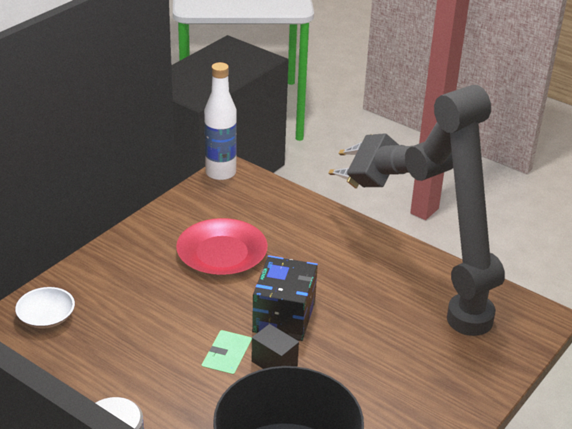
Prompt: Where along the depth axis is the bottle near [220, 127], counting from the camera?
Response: Approximately 1.96 meters.

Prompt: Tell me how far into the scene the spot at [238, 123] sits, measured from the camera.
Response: Approximately 3.07 meters.

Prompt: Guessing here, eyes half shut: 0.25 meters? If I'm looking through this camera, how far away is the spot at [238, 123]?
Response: Approximately 3.07 meters.

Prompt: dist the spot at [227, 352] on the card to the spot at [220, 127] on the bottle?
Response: Approximately 0.49 meters.

